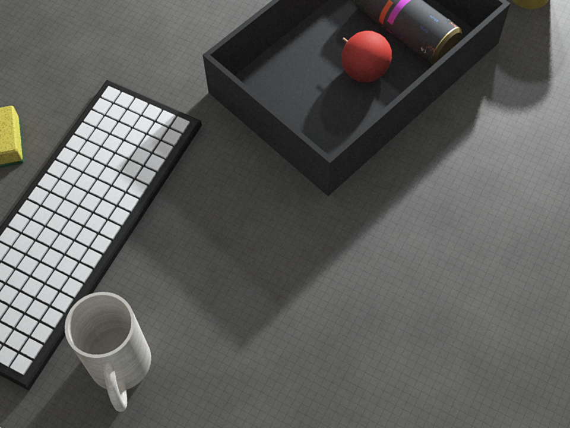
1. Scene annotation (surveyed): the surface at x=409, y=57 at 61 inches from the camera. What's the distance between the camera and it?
61 inches
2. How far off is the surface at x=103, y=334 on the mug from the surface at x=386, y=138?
Around 20.7 inches
